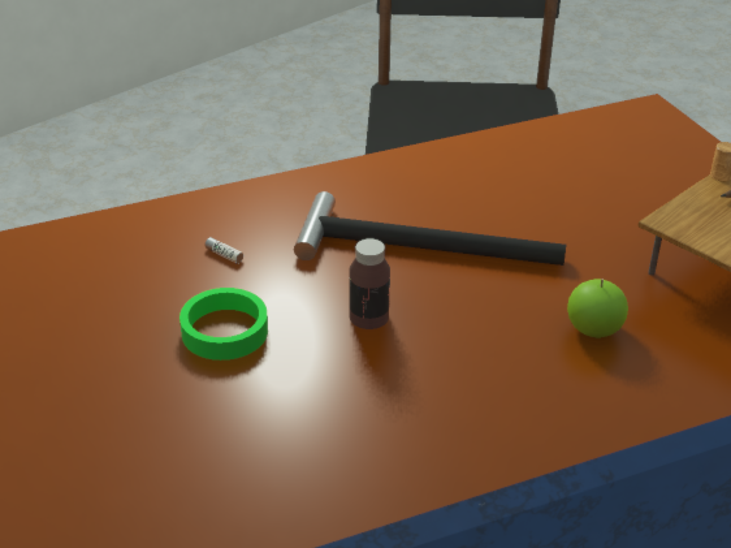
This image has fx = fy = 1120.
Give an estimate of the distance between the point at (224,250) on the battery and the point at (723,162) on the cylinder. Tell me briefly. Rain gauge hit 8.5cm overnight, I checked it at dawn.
59.1cm or so.
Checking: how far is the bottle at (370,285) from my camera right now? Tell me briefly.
118.5cm.
